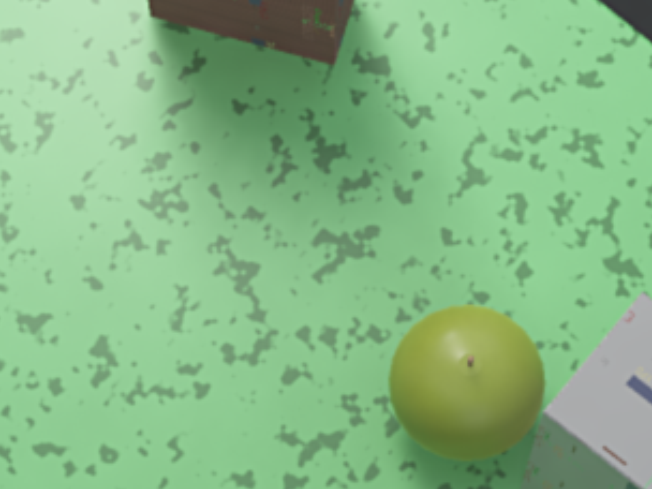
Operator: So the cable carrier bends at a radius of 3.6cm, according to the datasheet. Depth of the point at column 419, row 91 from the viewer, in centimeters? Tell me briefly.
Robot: The range from the camera to the point at column 419, row 91 is 137.9cm.
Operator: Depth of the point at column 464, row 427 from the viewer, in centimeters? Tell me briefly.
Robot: The camera is separated from the point at column 464, row 427 by 128cm.
